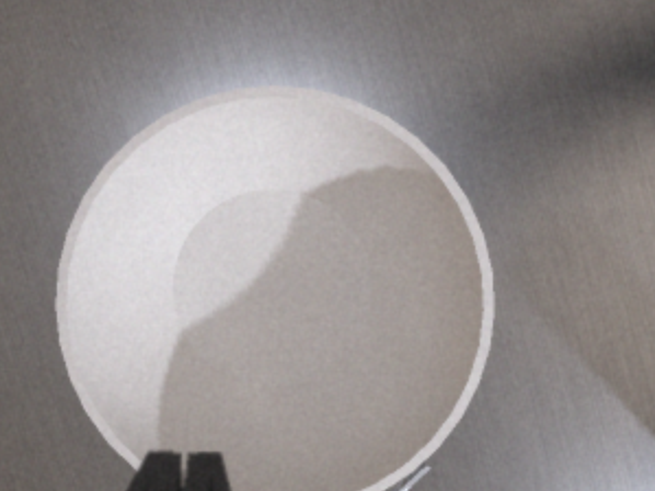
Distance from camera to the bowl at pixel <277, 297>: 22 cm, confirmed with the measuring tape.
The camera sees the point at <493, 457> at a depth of 23.5 cm.
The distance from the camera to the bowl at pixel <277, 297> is 22 cm.
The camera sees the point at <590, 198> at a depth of 23 cm.
